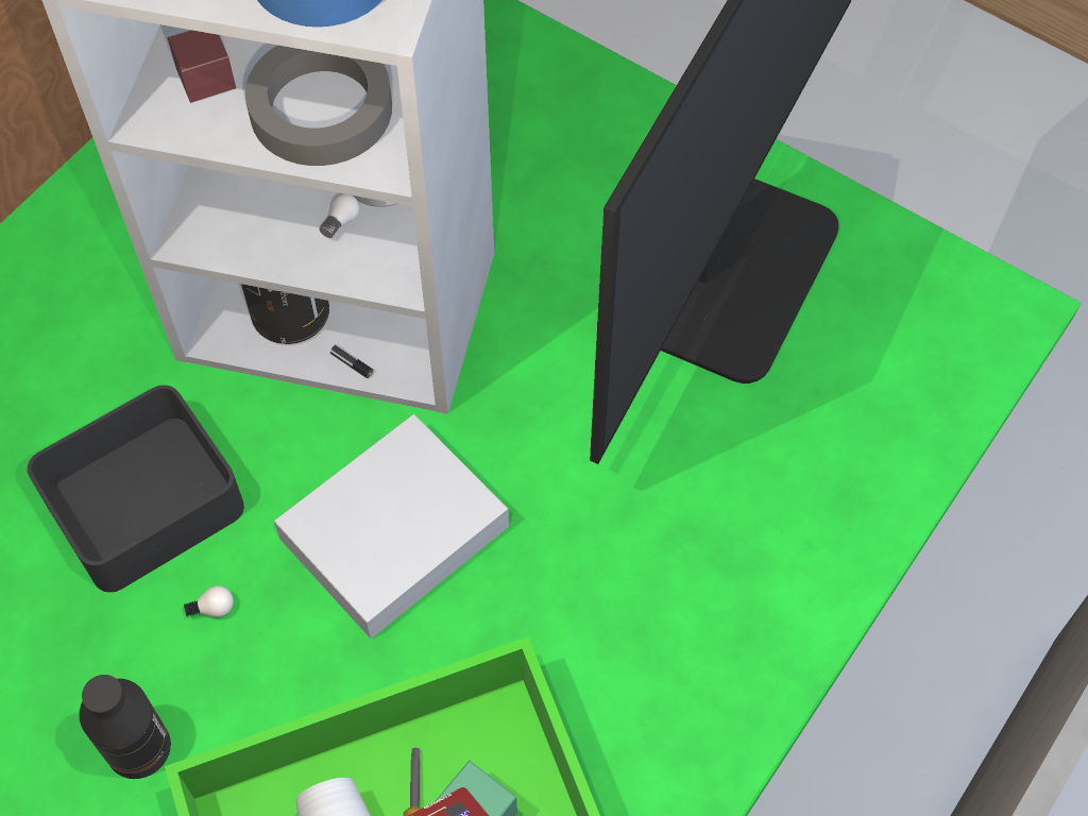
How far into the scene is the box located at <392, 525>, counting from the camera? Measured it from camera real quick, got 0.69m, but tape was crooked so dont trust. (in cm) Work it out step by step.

Real size ≈ 16.1 cm
Opposite edges: (320, 581), (463, 465)
Size in the image = sqrt((463 - 320)^2 + (581 - 465)^2) = 184 px
Focal length ≈ 1660 px
Depth = focal length * real size / size in the image = 1660 * 16.1 / 184 = 145.3 cm
